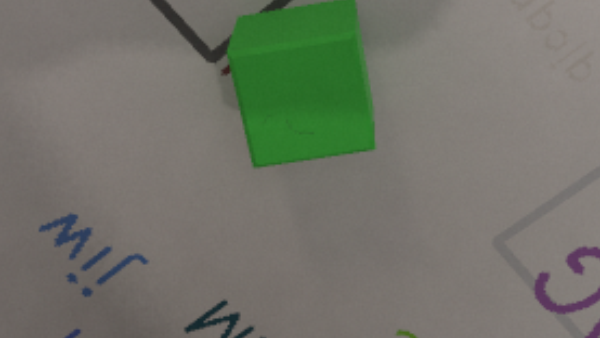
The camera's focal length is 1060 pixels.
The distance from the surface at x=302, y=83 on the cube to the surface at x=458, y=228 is 53 mm.
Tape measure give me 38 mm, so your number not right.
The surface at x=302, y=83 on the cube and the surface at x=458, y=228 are 38 mm apart.
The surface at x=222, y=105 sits 143 mm from the camera.
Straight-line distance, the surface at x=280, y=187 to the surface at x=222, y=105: 14 mm.
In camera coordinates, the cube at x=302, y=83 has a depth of 125 mm.
